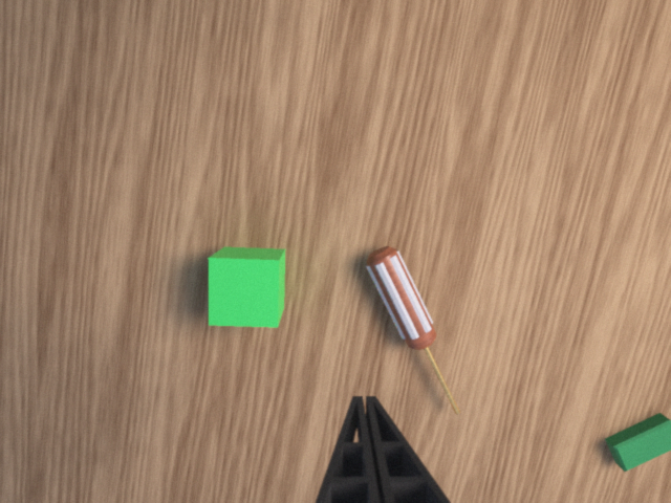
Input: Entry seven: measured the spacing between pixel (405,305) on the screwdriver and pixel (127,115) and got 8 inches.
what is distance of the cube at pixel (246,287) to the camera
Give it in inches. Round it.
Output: 9
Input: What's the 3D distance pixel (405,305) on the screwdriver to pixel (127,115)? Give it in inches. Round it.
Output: 8
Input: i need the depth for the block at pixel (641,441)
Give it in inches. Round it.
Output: 12
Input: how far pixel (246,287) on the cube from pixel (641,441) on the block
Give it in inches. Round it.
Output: 11
